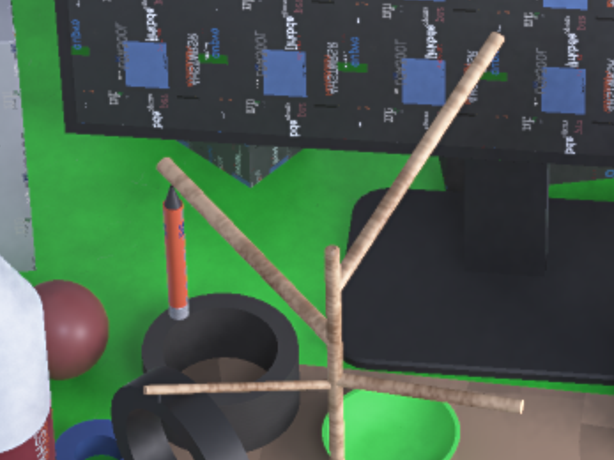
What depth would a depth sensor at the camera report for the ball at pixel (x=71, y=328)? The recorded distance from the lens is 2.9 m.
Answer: 2.9 m
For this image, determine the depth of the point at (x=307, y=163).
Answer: 3.09 m
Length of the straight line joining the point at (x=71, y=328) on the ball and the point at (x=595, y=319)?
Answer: 0.35 m
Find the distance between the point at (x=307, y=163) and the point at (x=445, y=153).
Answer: 0.2 m
